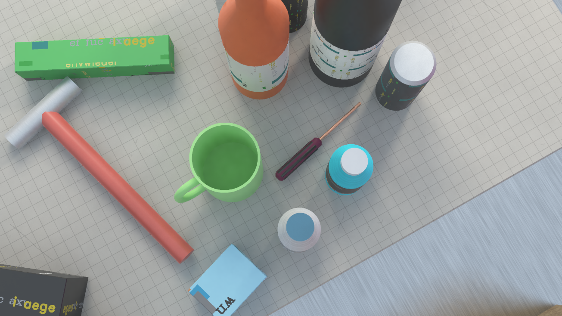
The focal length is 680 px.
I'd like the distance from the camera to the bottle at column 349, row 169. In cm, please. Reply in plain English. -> The distance between the lens and the bottle at column 349, row 169 is 76.1 cm.
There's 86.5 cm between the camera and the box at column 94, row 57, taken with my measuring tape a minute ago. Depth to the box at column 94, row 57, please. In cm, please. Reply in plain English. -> Along the camera's viewing axis, the box at column 94, row 57 is 86.5 cm out.
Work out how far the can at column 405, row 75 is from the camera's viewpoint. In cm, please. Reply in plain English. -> In camera coordinates, the can at column 405, row 75 has a depth of 76.6 cm.
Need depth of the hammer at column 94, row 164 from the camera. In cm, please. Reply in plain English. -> The depth of the hammer at column 94, row 164 is 86.1 cm.
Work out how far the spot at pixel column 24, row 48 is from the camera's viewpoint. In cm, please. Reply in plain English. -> Seen from the camera, the spot at pixel column 24, row 48 lies at a depth of 86.7 cm.
